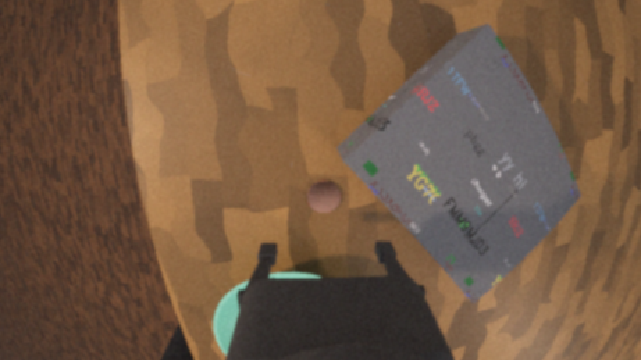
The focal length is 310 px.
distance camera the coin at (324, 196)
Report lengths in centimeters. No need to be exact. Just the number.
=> 23
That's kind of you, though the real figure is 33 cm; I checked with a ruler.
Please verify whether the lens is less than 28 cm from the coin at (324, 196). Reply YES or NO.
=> NO
